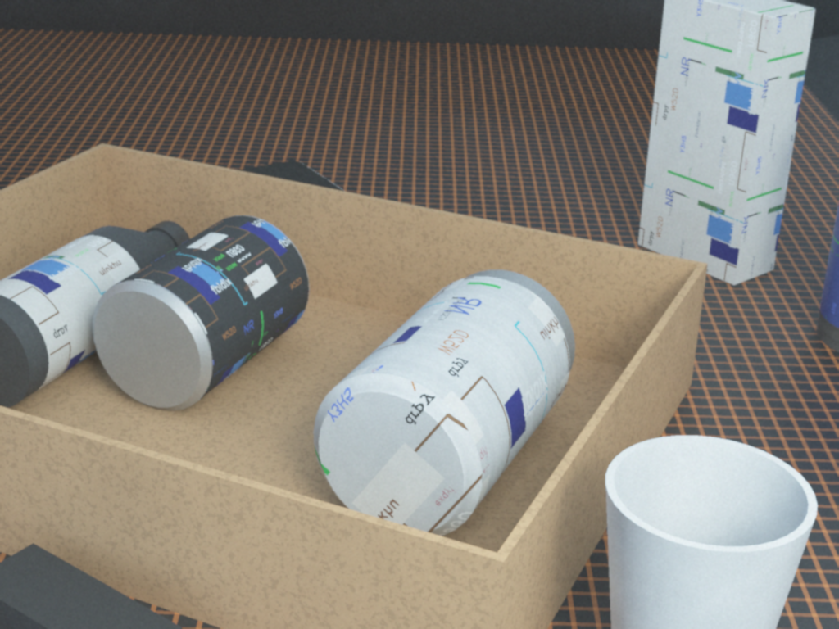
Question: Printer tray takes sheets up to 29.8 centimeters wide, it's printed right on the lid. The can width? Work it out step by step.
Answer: Depth ≈ 70.7 cm
Edges: (160, 257), (243, 364)
Size in the image = √((243 - 160)² + (364 - 257)²) = 135 px
Focal length ≈ 1340 px
Real size = depth · size in the image / focal length = 70.7 · 135 / 1340 = 7.1 cm
